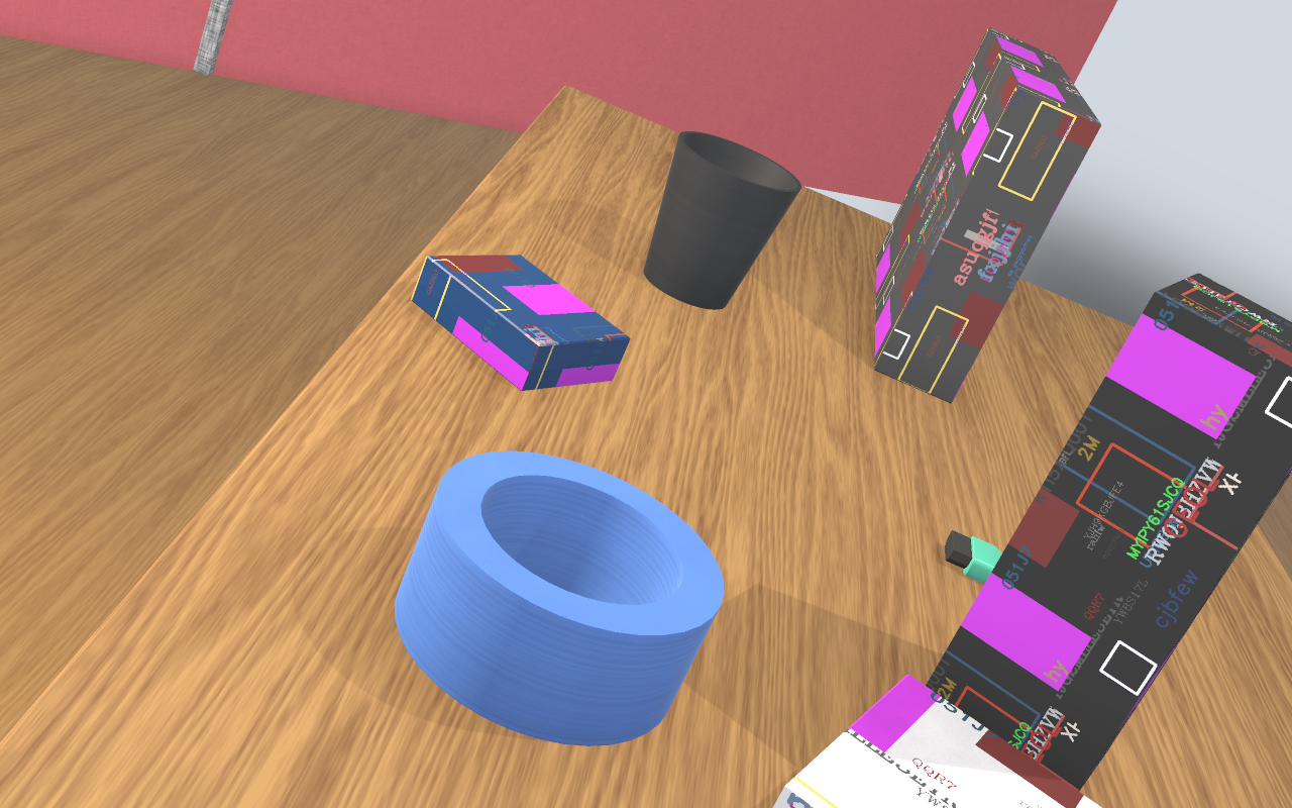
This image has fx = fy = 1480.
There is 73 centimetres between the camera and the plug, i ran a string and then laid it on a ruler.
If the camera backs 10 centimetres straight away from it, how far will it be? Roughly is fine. That comes to 83 centimetres.
